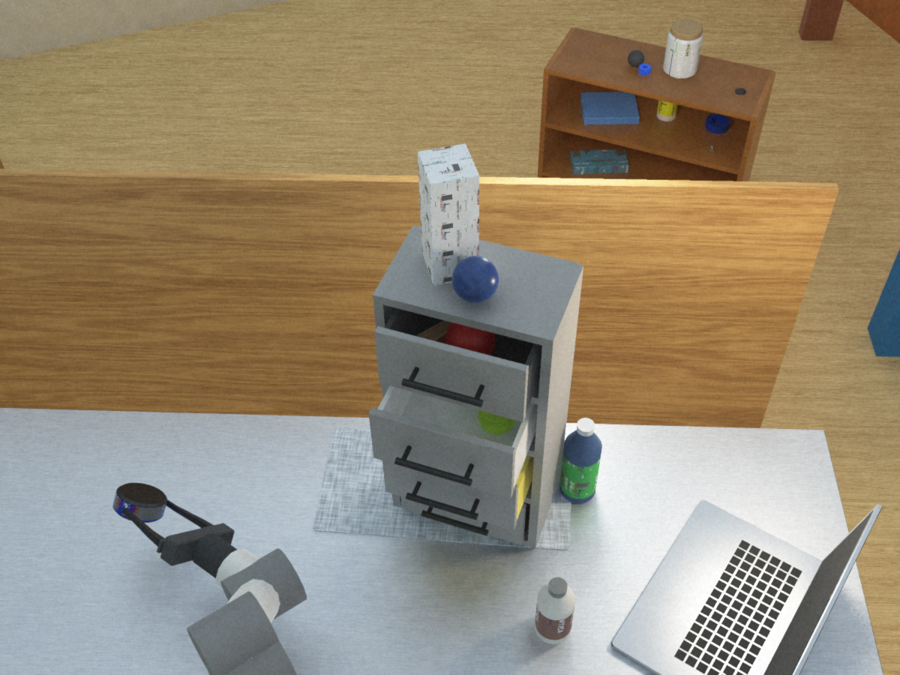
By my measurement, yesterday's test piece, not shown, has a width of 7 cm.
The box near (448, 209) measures 8 cm across.
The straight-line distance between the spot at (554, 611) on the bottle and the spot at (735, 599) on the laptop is 33 cm.
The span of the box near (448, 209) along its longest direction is 18 cm.
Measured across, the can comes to 8 cm.
